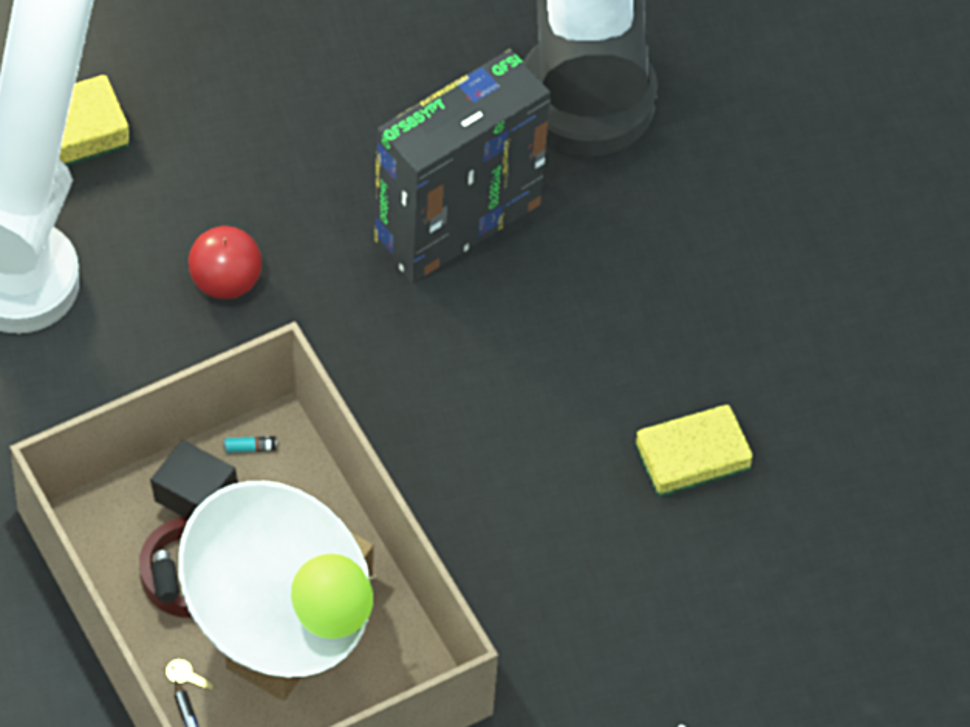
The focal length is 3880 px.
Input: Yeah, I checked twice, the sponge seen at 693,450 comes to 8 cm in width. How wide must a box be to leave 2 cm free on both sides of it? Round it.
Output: 12 cm
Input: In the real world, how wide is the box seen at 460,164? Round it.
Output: 25 cm
